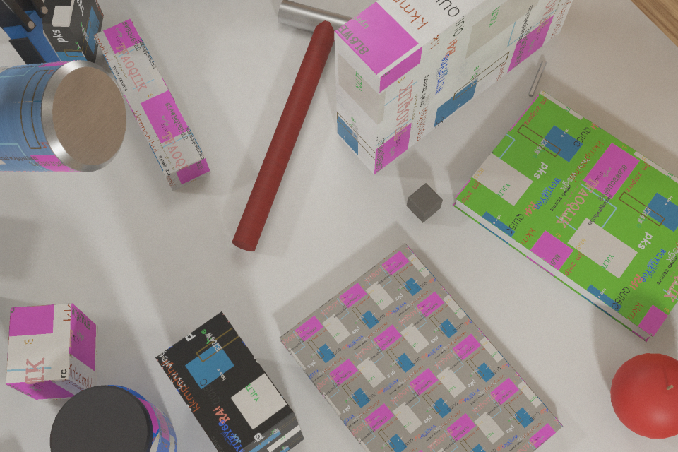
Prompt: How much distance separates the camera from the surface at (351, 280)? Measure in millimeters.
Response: 860 mm

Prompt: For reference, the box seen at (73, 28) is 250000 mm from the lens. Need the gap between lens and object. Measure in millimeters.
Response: That 250000 mm doesn't fit this picture. I'd estimate 879 mm.

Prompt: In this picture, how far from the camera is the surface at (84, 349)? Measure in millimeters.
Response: 793 mm

